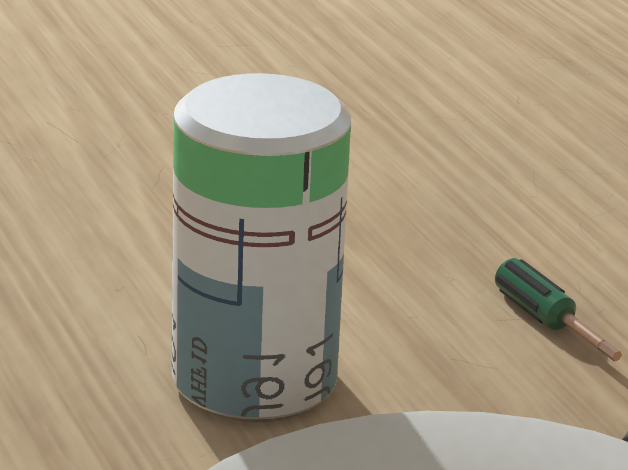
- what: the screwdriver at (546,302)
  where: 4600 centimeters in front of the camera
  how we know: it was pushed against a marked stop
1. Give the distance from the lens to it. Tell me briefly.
I think there's been a mix-up: it looks like 84 centimeters, not 4600 centimeters.
